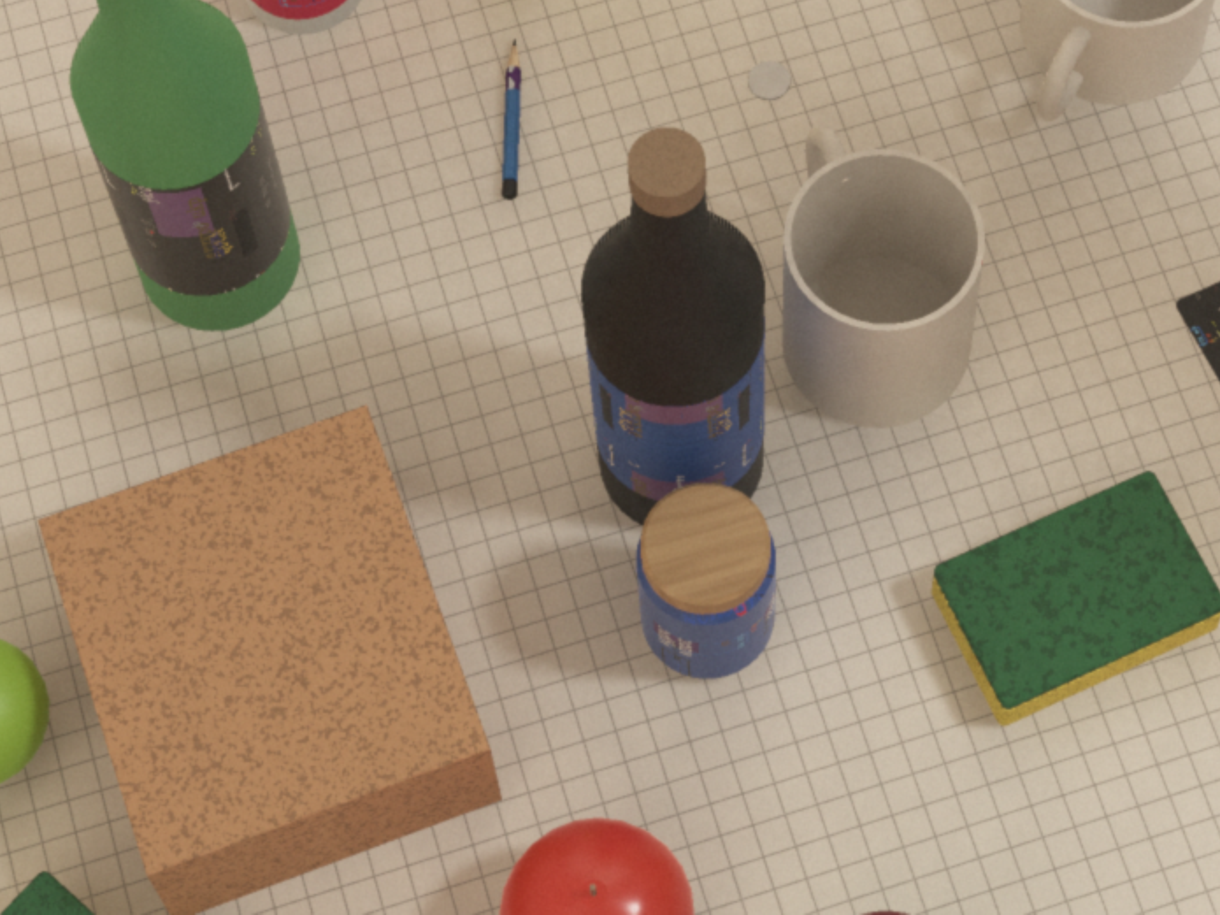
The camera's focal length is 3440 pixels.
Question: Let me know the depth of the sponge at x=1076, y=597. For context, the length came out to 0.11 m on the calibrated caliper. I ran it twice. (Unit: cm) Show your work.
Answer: Actual size = 11.0 cm, as given
Edge pixels: (961, 650), (1192, 543)
Apparent size = √((1192 − 961)² + (650 − 543)²) = 255 px
Depth = focal length × actual size / apparent size = 3440 × 11.0 / 255 = 148.4 cm
